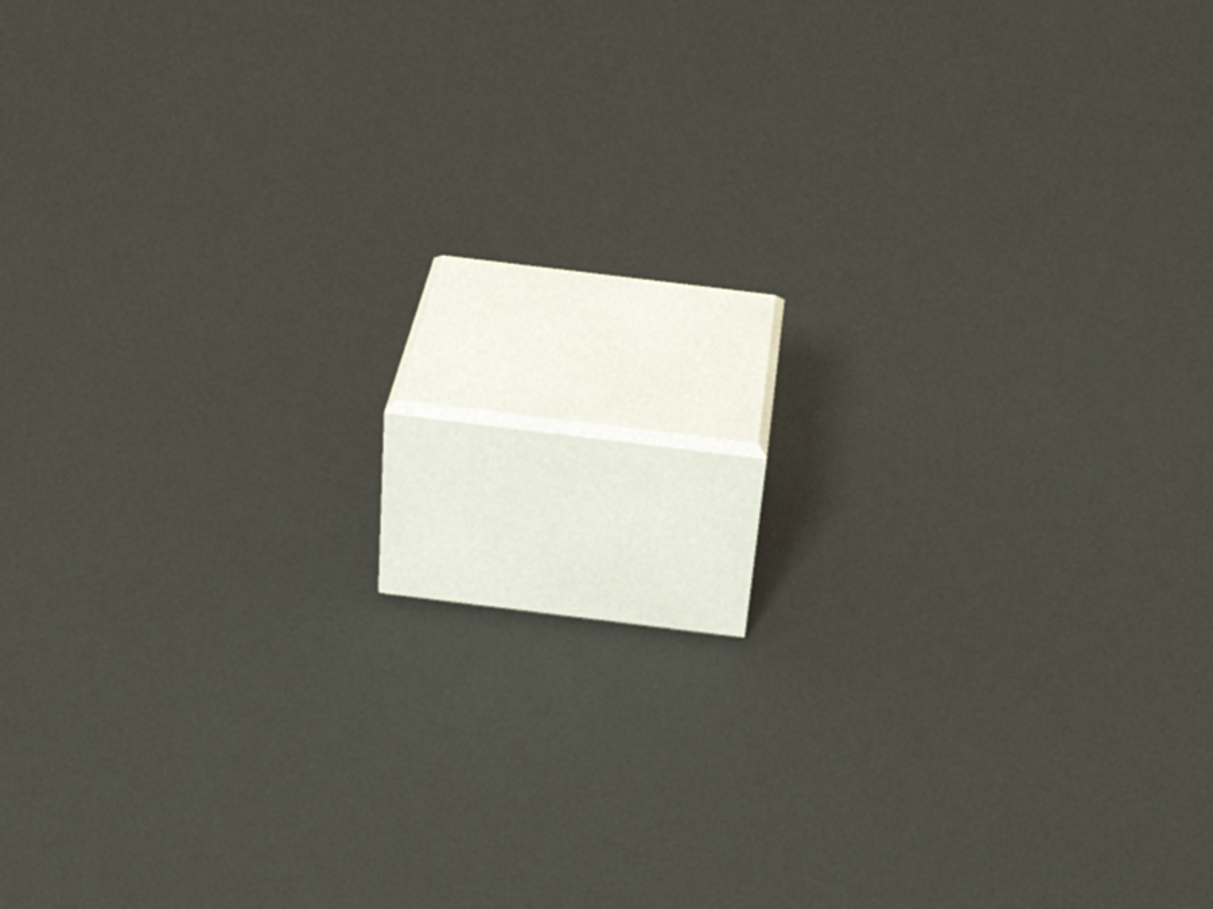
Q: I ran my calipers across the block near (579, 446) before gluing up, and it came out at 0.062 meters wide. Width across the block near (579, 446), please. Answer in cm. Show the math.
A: Actual span ≈ 6.2 cm (as stated)
Answer: 6.2 cm
